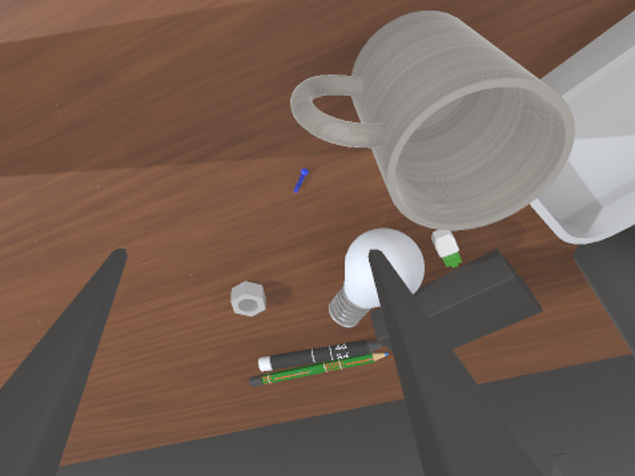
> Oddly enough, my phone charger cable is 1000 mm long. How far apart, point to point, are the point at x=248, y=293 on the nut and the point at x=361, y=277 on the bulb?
97 mm
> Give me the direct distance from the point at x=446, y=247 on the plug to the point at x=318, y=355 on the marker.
161 mm
